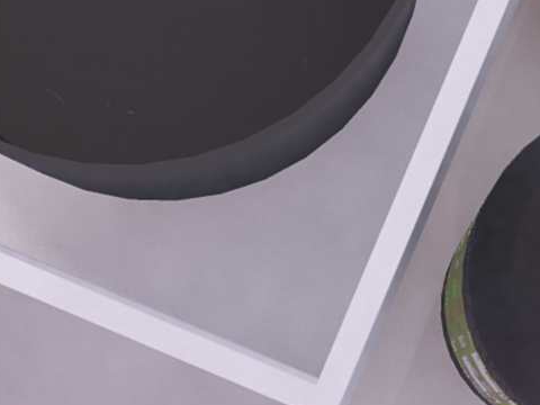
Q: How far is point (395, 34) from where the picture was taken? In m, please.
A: 0.541 m.
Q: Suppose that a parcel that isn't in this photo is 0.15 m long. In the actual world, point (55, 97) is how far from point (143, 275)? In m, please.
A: They're about 0.062 m apart.
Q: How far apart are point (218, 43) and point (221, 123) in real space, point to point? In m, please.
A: About 0.025 m apart.
